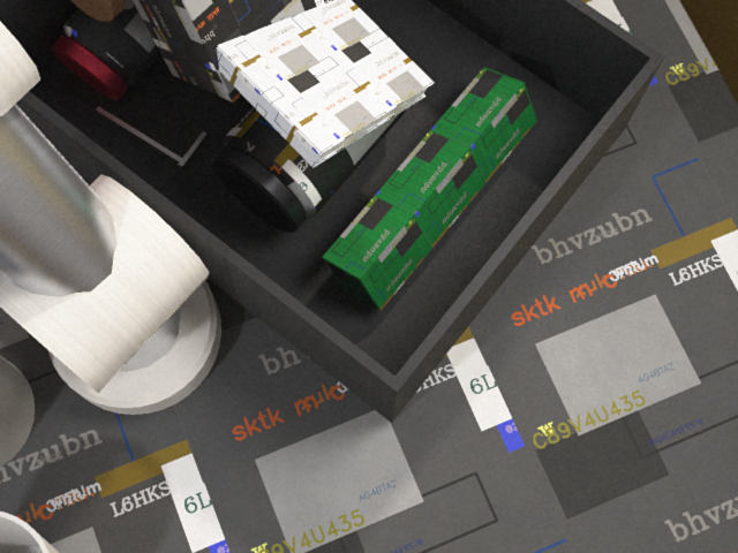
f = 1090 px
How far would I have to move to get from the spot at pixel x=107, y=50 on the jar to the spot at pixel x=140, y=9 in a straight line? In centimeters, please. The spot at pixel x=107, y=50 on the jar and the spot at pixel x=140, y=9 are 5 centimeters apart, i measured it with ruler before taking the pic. 5
